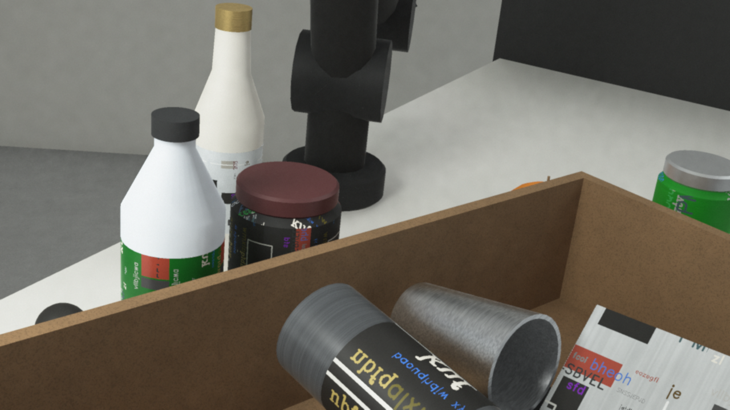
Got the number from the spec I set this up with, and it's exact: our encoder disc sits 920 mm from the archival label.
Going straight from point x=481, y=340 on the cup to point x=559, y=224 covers 256 mm.
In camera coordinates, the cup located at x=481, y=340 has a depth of 601 mm.
